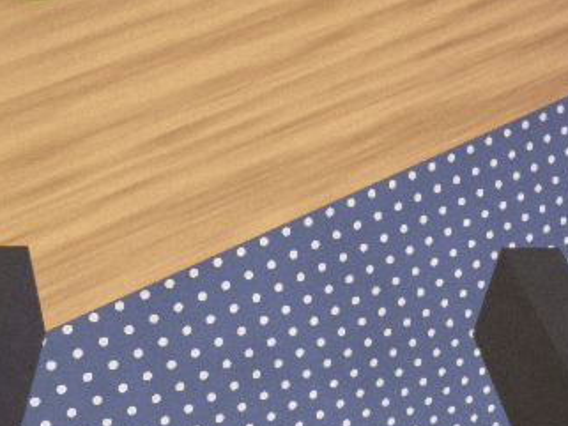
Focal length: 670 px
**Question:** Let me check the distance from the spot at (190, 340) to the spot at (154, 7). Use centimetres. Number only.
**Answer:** 14.7

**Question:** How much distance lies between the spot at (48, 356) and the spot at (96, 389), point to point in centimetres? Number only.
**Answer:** 2.7

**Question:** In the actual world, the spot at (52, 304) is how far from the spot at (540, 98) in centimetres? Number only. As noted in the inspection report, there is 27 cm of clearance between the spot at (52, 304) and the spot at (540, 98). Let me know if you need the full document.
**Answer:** 27

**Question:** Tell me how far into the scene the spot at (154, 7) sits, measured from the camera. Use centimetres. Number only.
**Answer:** 27.7

